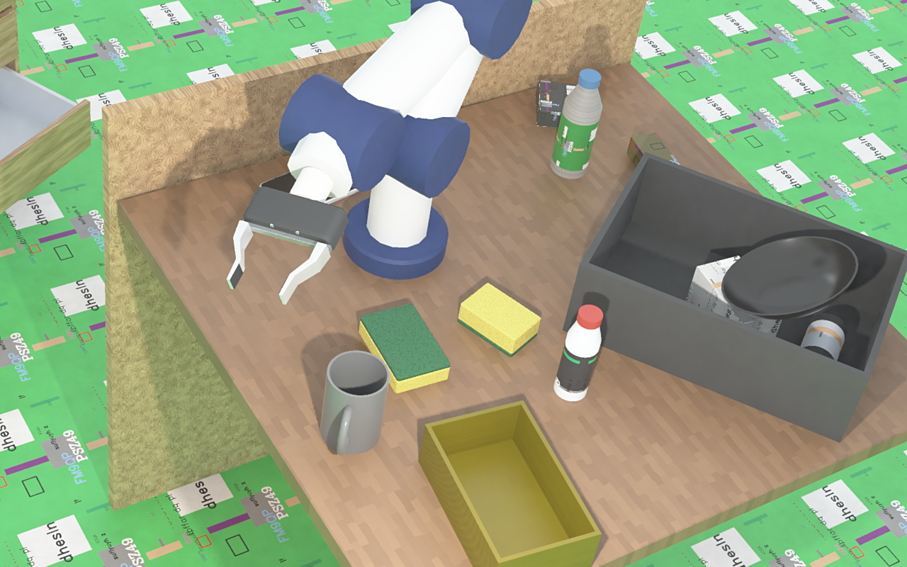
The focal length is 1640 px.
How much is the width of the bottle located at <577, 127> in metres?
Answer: Approximately 0.05 m
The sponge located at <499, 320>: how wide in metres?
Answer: Approximately 0.06 m
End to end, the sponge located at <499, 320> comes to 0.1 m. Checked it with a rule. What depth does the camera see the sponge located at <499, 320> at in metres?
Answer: Approximately 2.15 m
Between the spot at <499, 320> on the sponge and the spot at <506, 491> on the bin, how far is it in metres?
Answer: Approximately 0.26 m
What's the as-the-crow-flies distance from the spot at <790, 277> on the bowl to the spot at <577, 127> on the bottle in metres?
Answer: Approximately 0.39 m
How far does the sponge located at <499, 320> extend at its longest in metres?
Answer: 0.1 m
